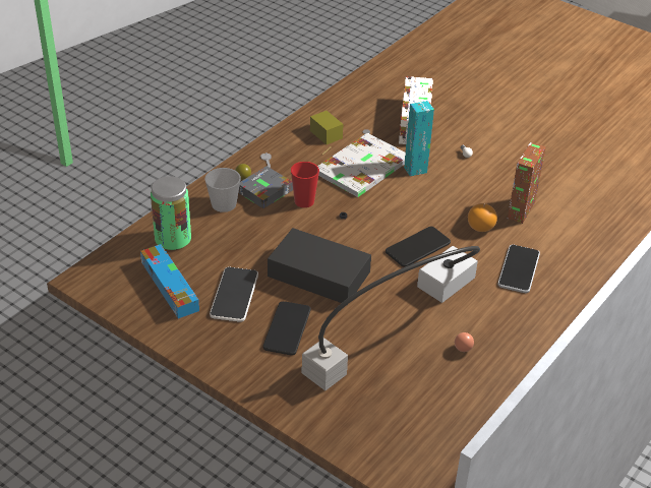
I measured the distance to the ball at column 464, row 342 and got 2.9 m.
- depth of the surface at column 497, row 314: 3.05 m
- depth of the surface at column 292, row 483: 4.09 m
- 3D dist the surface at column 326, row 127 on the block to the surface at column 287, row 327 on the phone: 0.89 m
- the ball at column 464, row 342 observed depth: 2.9 m
